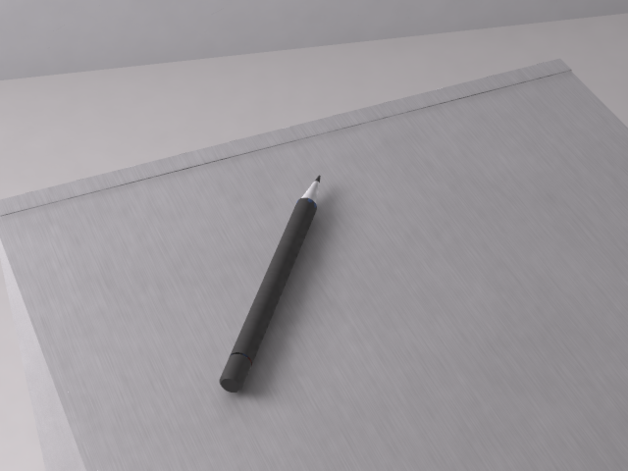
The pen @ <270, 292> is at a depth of 595 mm.
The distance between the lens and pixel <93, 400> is 562 mm.
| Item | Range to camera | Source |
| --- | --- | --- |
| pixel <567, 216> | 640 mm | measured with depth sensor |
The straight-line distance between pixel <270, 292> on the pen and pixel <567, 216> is 143 mm.
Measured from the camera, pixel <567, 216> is 640 mm away.
